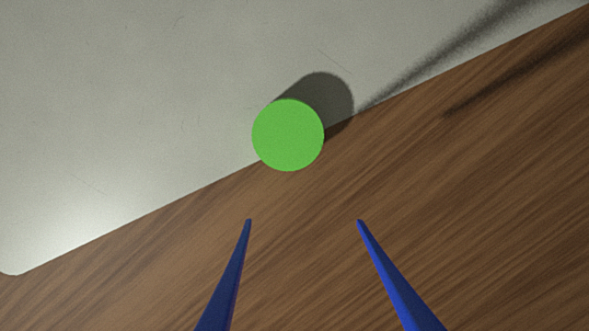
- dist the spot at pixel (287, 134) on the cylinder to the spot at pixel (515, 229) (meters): 0.17
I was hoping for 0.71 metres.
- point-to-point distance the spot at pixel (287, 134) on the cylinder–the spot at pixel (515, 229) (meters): 0.17
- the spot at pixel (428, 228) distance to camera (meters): 0.23
